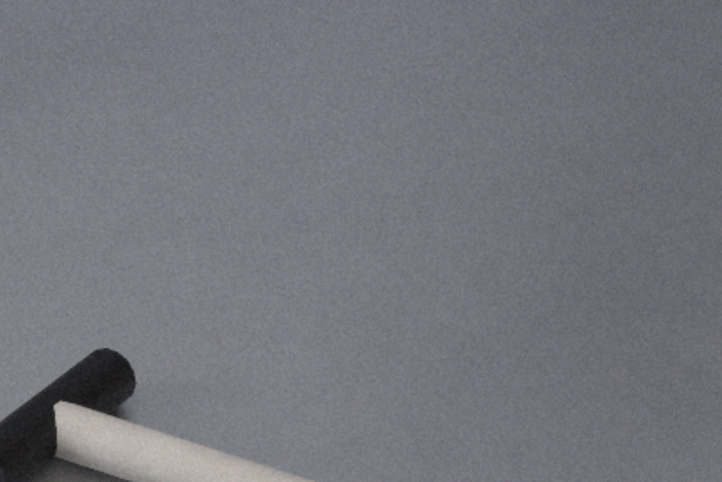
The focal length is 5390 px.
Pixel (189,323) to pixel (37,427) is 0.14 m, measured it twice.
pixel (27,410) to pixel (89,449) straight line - 0.03 m
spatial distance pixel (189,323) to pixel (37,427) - 0.14 m
